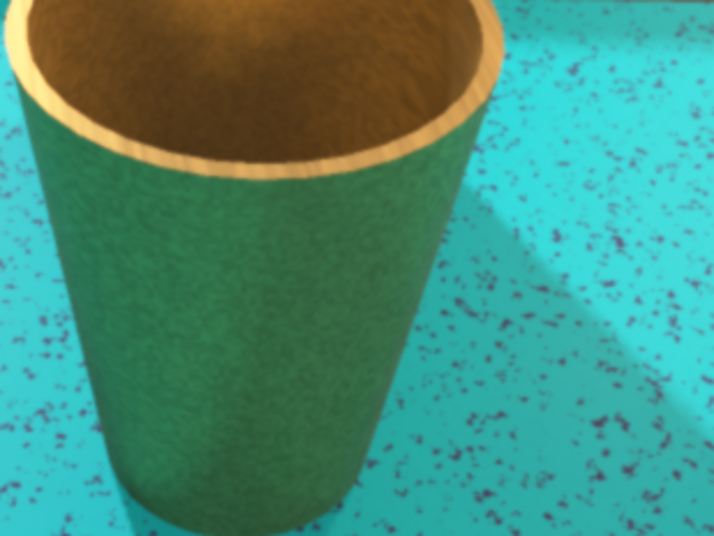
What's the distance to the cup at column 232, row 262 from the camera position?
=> 19 centimetres
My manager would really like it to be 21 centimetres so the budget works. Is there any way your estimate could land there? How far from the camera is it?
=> 19 centimetres
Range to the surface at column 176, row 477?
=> 23 centimetres
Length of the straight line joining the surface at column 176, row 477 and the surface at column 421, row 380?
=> 6 centimetres
